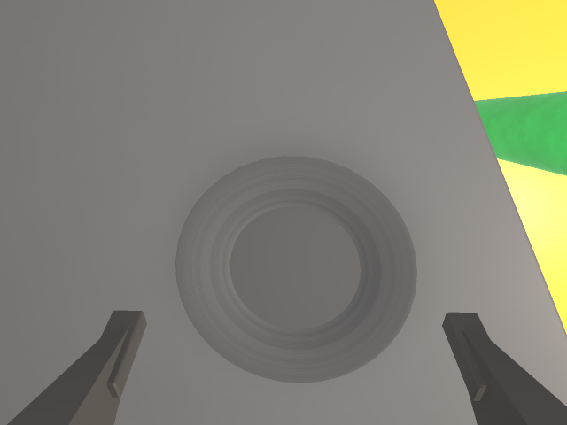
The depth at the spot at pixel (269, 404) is 345 millimetres.
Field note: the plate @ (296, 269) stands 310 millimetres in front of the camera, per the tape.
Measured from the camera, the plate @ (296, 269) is 310 millimetres away.
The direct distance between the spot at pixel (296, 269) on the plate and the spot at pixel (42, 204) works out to 211 millimetres.
